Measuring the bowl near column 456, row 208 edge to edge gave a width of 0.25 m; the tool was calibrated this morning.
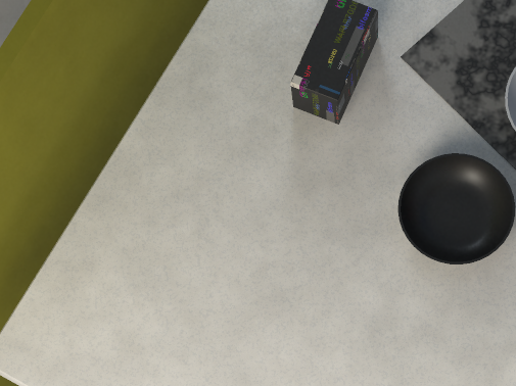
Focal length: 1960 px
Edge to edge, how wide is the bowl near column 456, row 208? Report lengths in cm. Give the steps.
True size ~ 25.0 cm (as stated)
There's nothing to calculate: the width is 25.0 cm.
